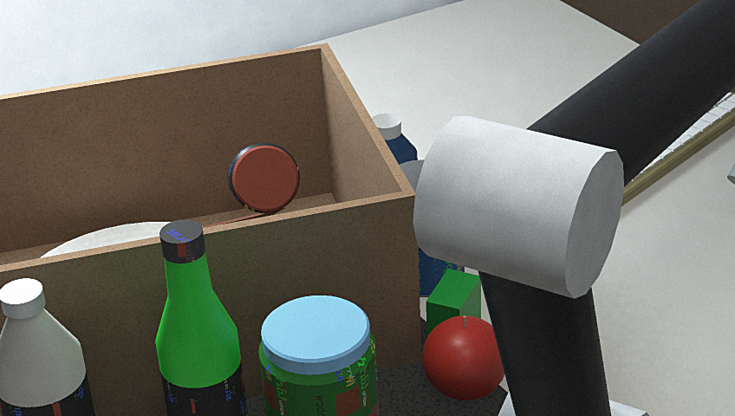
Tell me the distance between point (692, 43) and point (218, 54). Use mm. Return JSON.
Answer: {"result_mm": 923}
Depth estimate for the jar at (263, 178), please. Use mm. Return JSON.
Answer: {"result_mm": 1148}
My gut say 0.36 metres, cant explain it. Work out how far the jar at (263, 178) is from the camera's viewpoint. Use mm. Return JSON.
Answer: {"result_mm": 1148}
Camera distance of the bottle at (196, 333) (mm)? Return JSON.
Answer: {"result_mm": 936}
